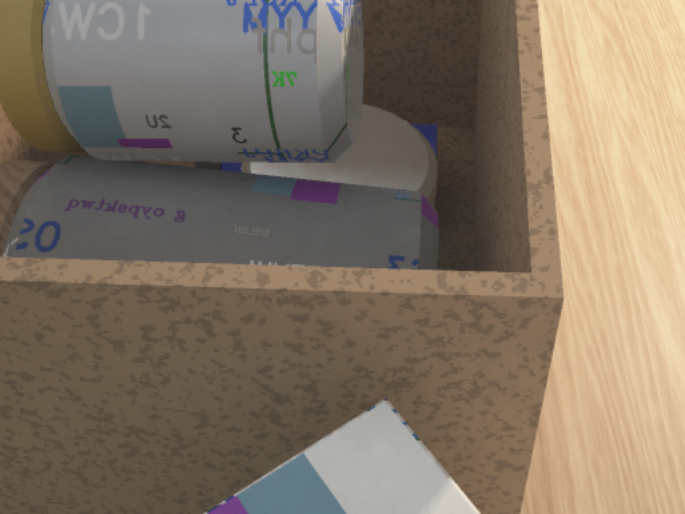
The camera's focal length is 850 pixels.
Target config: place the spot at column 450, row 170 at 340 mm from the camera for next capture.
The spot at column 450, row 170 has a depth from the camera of 473 mm.
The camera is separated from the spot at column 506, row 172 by 214 mm.
